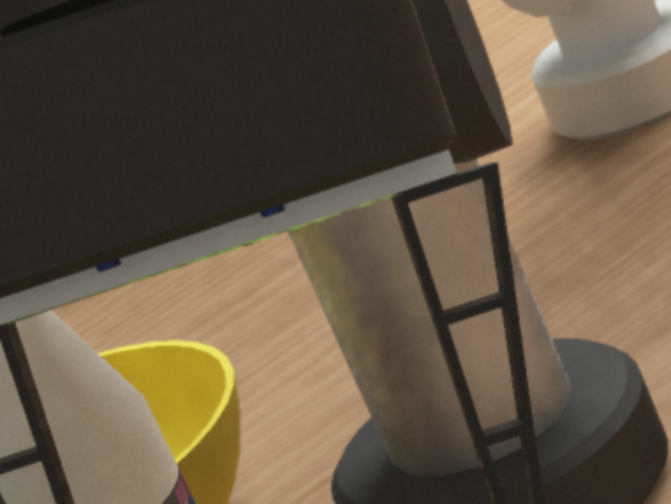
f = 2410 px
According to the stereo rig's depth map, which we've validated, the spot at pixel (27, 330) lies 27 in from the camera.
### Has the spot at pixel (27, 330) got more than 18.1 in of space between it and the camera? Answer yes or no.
Yes.

